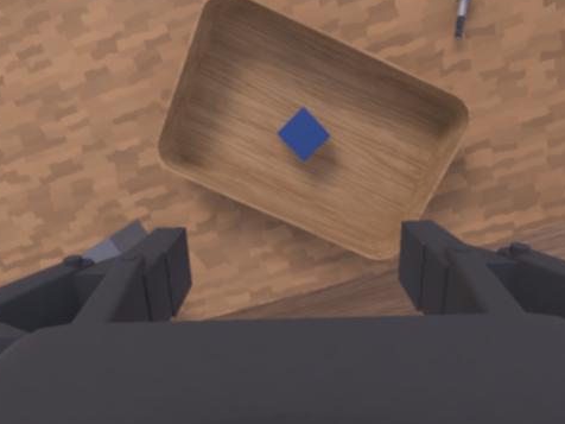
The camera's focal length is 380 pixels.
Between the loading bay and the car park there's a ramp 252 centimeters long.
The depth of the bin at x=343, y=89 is 39.2 centimeters.
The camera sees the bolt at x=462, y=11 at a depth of 35.9 centimeters.
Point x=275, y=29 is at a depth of 38.1 centimeters.
